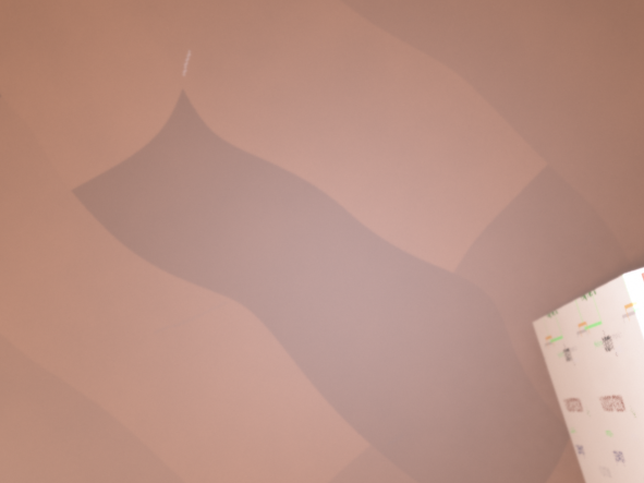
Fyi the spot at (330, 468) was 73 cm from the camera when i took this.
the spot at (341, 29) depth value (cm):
74.8
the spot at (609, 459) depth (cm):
62.8
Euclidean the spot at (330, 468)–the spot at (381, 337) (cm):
5.9
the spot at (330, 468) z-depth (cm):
73
